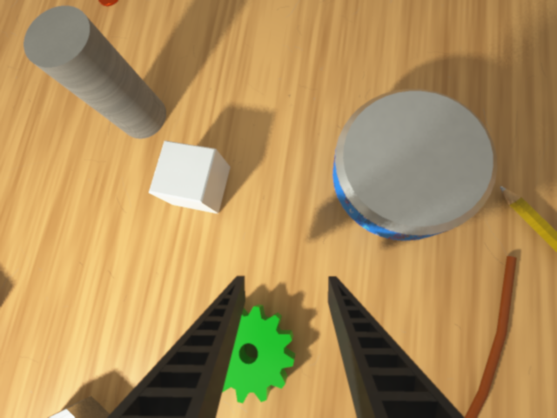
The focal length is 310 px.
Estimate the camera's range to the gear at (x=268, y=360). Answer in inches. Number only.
6.9
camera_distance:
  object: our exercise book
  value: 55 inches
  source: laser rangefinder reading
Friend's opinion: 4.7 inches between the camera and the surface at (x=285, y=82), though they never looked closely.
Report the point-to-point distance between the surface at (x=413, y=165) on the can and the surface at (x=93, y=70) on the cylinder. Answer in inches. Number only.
6.9
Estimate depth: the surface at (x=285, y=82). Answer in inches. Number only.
8.9
